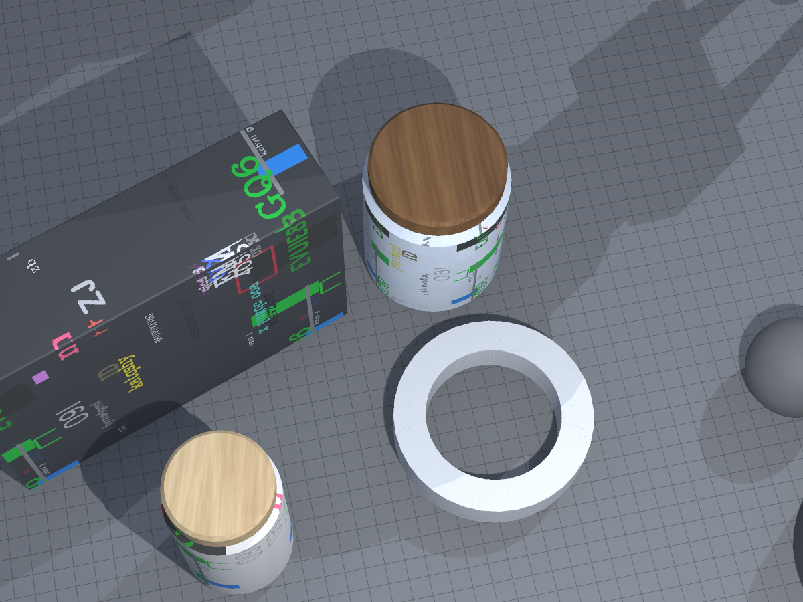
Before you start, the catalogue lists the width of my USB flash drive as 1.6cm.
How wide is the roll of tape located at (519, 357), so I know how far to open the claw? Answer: 11.1cm
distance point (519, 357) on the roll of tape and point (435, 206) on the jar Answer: 11.8cm
